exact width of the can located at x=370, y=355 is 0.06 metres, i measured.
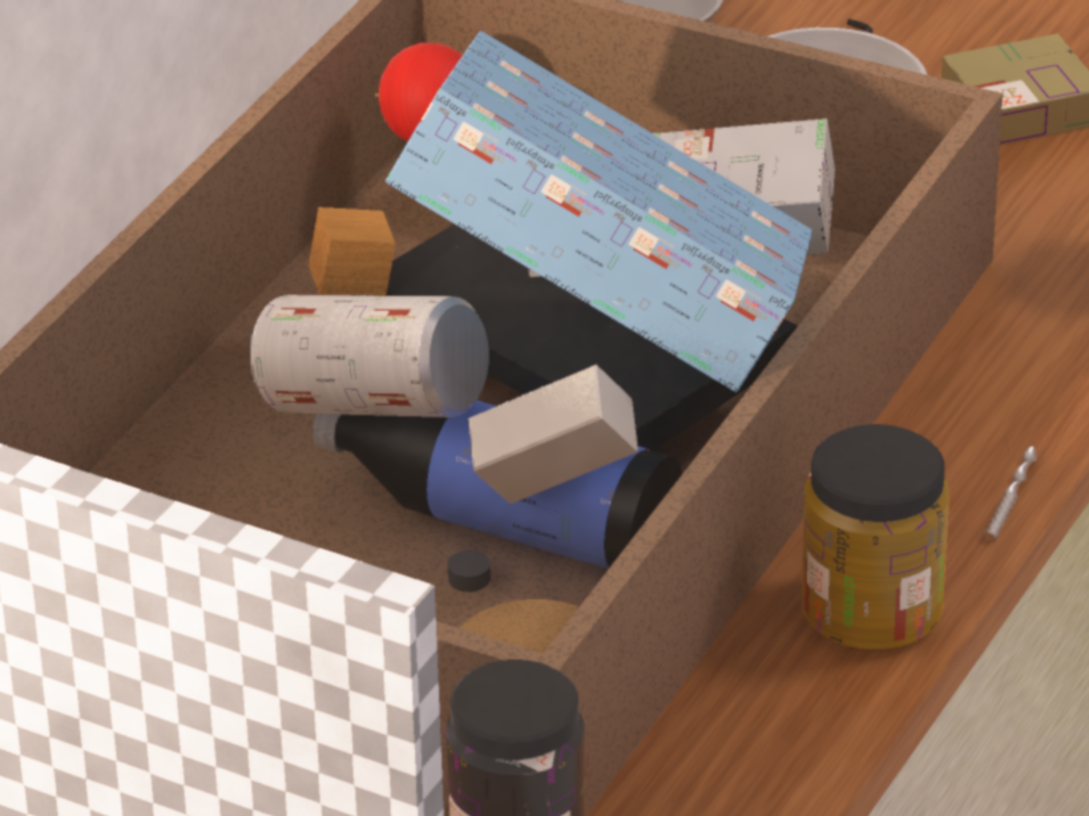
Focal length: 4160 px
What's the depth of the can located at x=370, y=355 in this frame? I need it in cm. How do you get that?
Actual size = 6.0 cm (given)
Edges: (368, 414), (370, 297)
Size in the image = √((370 - 368)² + (414 - 297)²) = 117 px
Depth = focal length × actual size / size in the image = 4160 × 6.0 / 117 = 213.3 cm
